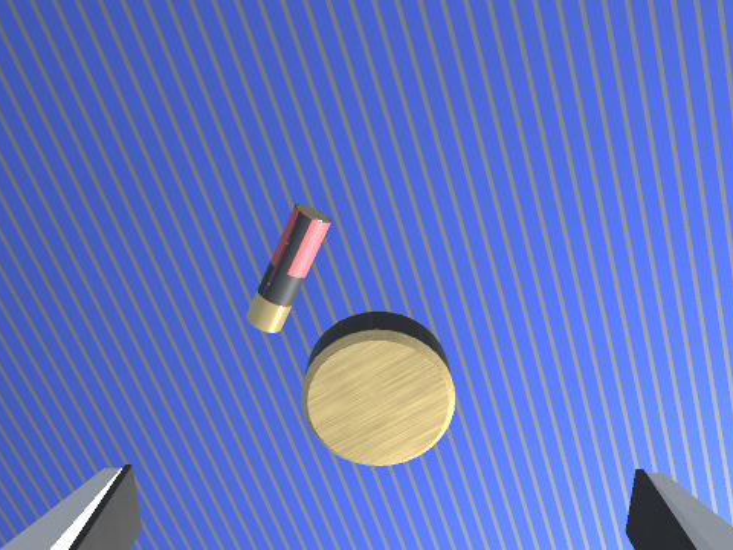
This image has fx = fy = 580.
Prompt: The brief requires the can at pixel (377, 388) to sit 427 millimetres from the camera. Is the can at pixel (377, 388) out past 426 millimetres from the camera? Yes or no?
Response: no

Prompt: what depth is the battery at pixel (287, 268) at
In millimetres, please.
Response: 309

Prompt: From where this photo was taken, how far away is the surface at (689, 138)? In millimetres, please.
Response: 304

